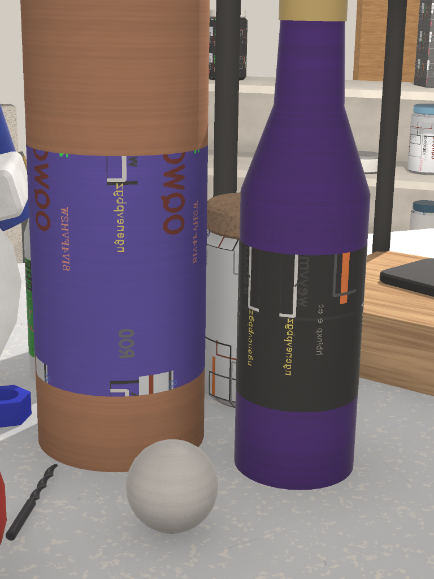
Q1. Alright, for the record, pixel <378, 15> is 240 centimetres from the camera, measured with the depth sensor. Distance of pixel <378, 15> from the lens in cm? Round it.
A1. 240 centimetres

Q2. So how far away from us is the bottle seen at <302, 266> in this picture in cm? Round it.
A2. ~31 centimetres

